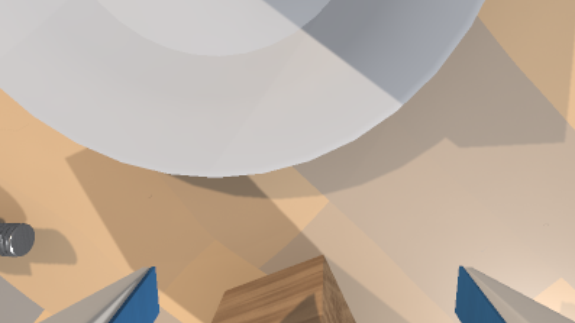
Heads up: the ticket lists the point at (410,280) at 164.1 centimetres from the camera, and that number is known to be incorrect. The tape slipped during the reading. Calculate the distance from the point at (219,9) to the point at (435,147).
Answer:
About 11.2 centimetres
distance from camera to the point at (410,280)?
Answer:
About 19.3 centimetres
